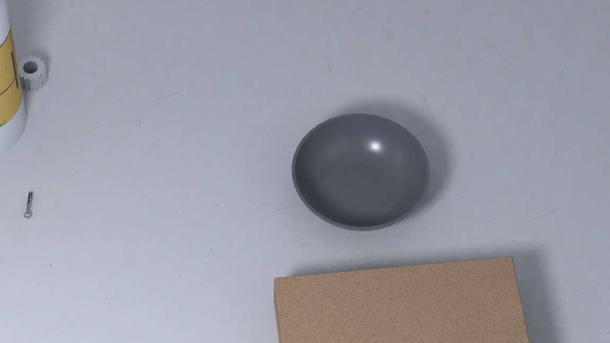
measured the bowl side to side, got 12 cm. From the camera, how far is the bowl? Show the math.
Real span ≈ 12.0 cm (given)
Opposite edges: (292, 172), (429, 172)
Span in pixels = 429 - 292 = 137 px
Focal length ≈ 1990 px
Distance = focal length · real span / span in pixels = 1990 · 12.0 / 137 = 174.3 cm
